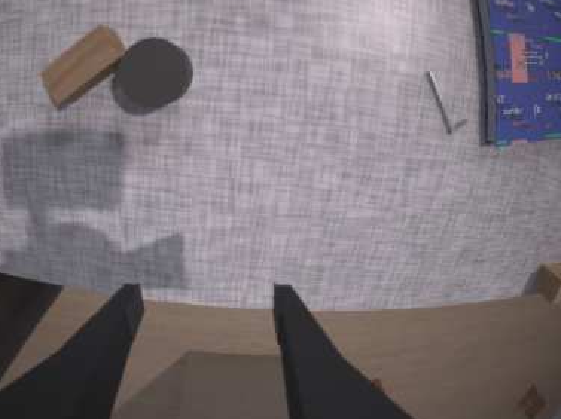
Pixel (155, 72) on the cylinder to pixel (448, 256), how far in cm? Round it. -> About 22 cm
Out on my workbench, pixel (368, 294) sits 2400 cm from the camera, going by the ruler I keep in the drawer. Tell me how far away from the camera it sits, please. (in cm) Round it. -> I think there's been a mix-up: it looks like 22 cm, not 2400 cm.
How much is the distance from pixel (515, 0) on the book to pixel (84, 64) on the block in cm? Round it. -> About 25 cm
